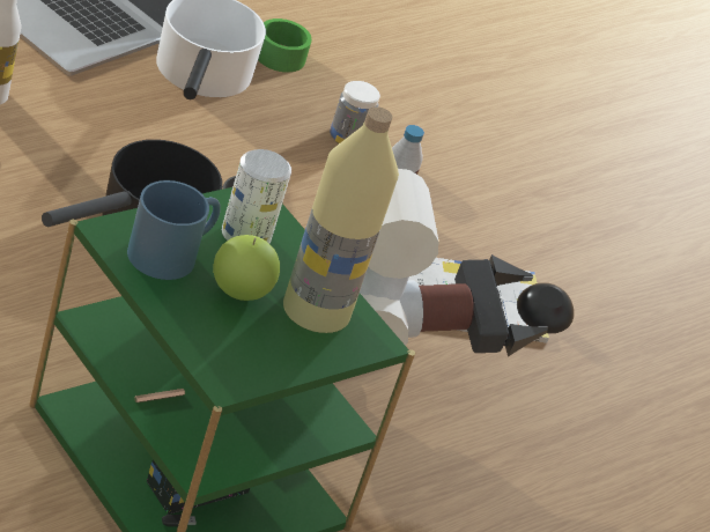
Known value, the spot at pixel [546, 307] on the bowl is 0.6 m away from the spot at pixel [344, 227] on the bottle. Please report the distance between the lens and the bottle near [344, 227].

Depth: 2.56 m.

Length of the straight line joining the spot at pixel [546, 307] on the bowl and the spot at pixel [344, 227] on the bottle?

0.6 m

